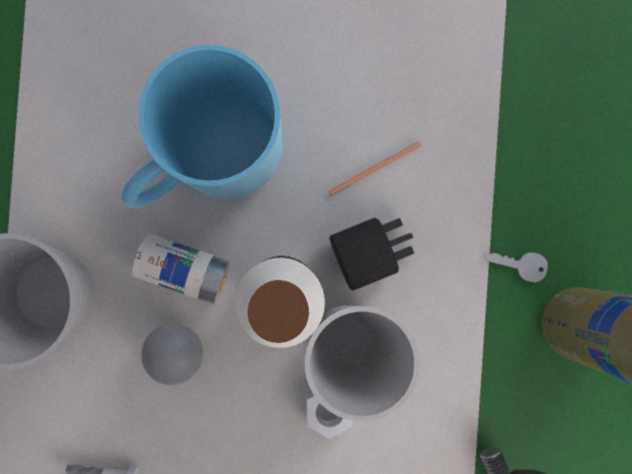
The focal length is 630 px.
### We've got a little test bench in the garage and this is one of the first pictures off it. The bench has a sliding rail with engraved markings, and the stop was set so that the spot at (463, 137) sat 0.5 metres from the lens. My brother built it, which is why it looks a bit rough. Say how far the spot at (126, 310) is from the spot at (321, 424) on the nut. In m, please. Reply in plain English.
Straight line: 0.17 metres.

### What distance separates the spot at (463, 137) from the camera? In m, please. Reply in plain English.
It's 0.5 metres away.

